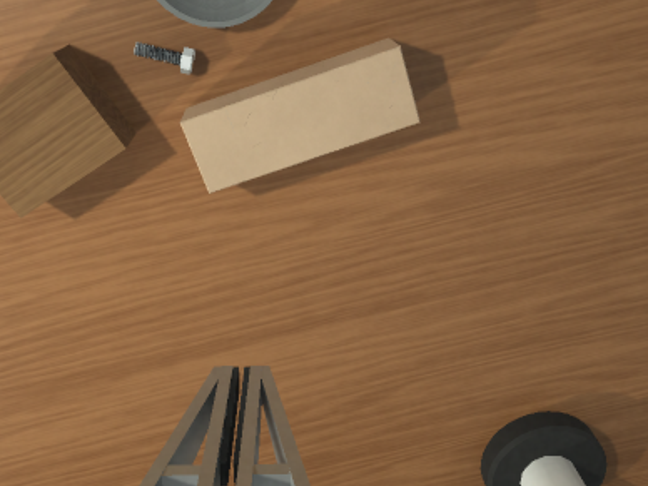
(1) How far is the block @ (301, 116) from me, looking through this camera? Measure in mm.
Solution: 380 mm
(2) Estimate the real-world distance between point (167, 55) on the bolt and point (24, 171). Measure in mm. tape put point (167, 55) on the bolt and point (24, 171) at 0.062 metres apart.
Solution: 62 mm
